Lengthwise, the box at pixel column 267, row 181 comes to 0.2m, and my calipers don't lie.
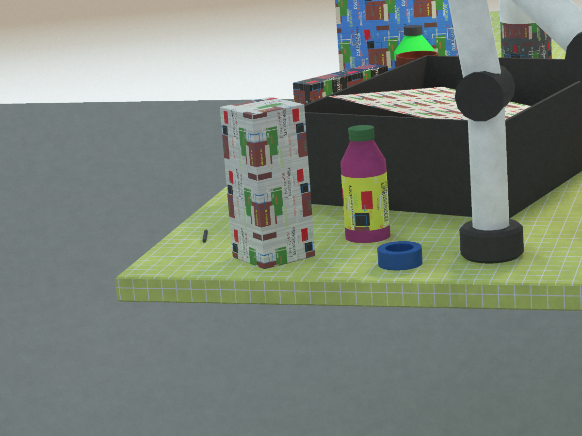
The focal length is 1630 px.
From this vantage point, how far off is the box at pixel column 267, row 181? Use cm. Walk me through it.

True span = 20.0 cm (given)
Edges: (261, 99), (275, 266)
Apparent span = √((275 − 261)² + (266 − 99)²) = 168 px
Depth = focal length × true span ÷ apparent span = 1630 × 20.0 ÷ 168 = 194.0 cm
